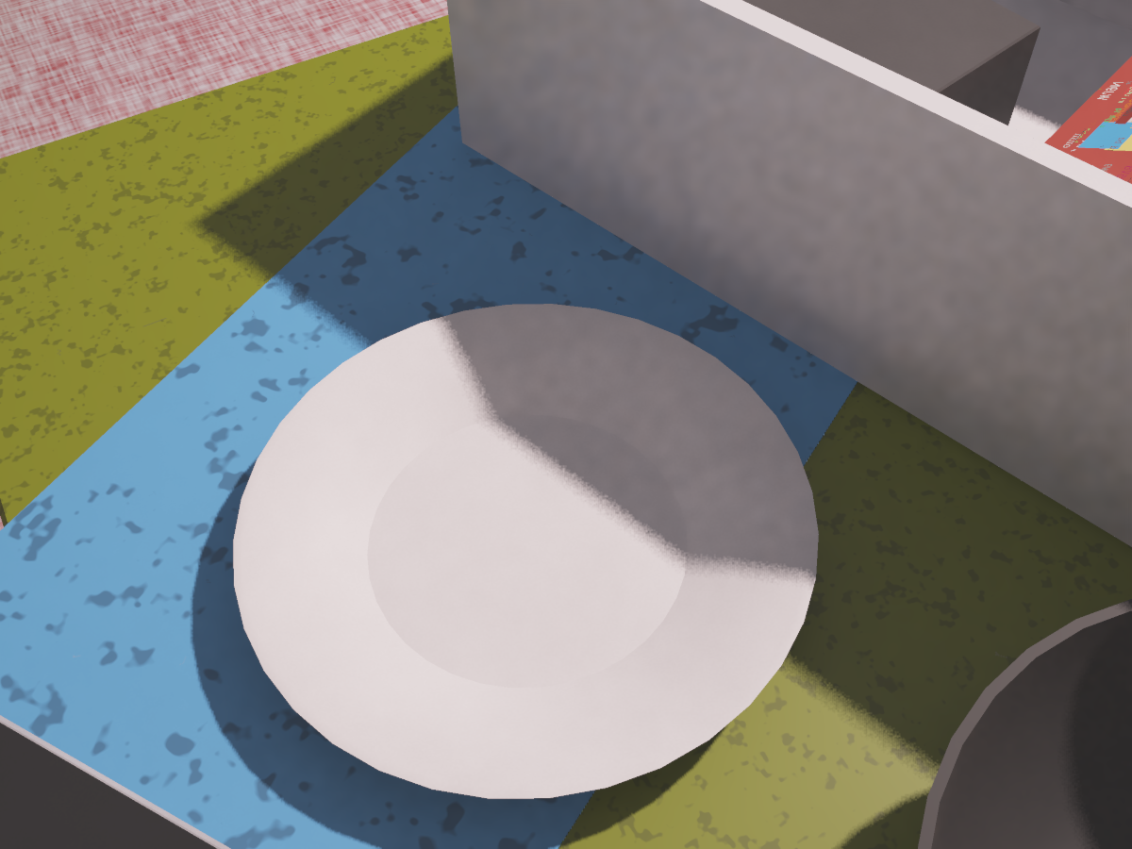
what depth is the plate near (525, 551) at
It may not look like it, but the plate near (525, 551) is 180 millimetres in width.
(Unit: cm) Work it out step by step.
Real span = 18.0 cm (as stated)
Edge pixels: (234, 557), (817, 545)
Span in the image = √((817 − 234)² + (557 − 545)²) = 583 px
Focal length ≈ 1240 px
Distance = focal length × real span ÷ span in the image = 1240 × 18.0 ÷ 583 = 38.3 cm
